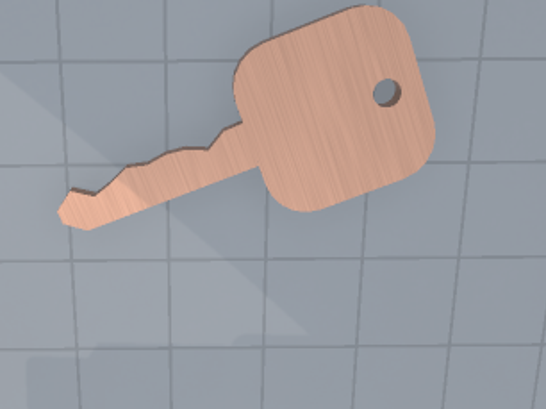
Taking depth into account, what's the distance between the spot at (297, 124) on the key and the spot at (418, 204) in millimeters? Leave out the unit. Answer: 24
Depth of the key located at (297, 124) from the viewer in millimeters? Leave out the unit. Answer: 119
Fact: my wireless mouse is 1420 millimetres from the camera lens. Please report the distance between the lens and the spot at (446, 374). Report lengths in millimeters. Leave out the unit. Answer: 137
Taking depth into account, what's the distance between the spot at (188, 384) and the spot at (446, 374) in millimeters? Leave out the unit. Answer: 42
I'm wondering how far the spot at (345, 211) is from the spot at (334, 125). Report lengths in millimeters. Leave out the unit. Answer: 14
